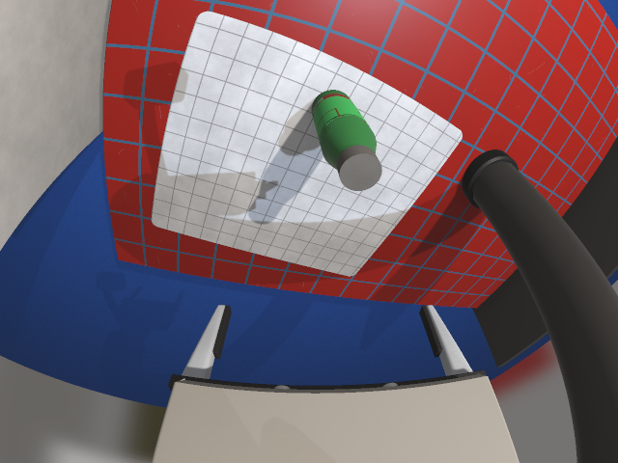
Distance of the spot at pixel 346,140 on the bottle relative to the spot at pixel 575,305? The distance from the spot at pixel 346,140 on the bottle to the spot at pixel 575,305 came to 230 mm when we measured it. I get 230 mm.
